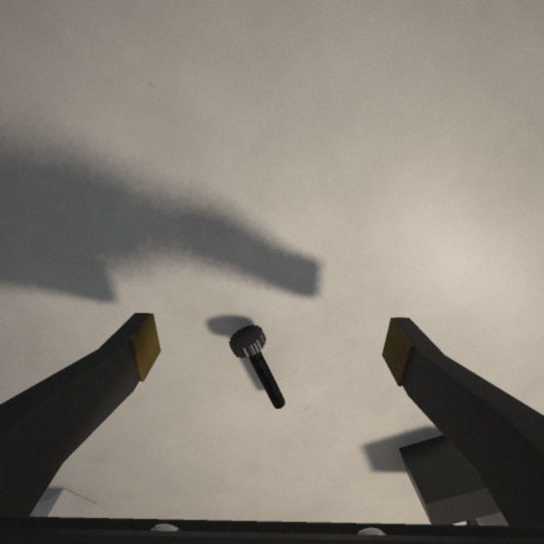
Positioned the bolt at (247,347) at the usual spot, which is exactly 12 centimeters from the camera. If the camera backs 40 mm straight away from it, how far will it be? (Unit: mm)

That would be 160 mm.

